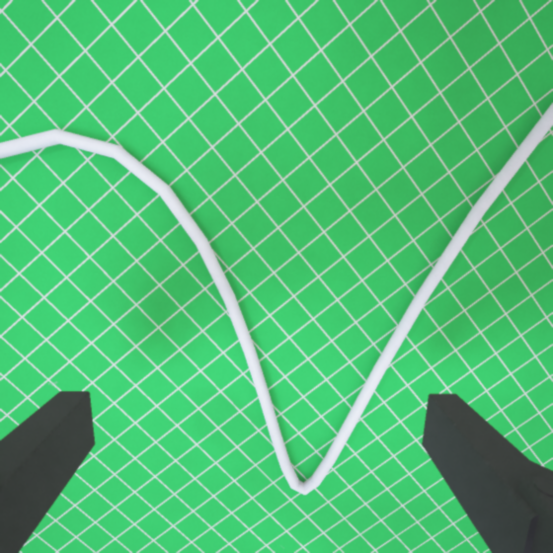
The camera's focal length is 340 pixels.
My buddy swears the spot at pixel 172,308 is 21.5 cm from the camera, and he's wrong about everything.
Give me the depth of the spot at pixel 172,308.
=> 13.1 cm.
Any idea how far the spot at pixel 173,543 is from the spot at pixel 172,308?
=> 11.2 cm.
